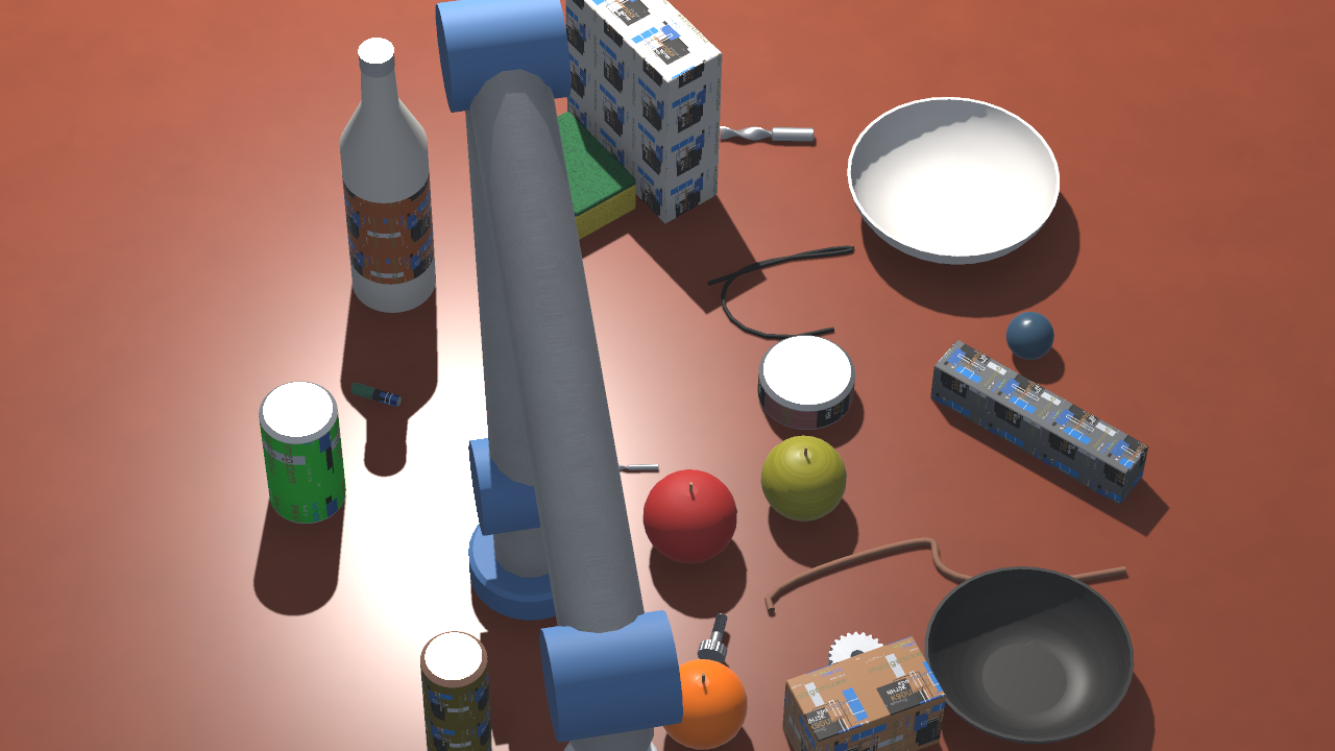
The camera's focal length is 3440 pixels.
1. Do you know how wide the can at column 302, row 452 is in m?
Approximately 0.07 m.
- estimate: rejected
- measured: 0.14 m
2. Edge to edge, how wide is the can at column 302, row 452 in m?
0.14 m
